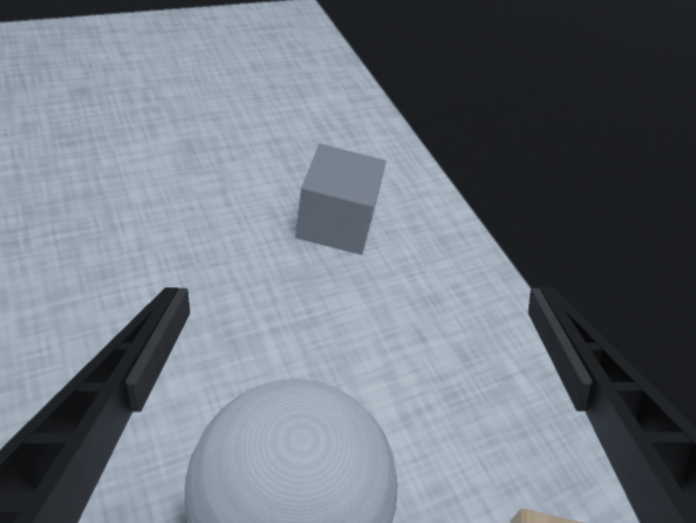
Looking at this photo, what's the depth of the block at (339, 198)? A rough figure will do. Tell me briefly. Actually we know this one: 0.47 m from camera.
You said it's 0.47 m.
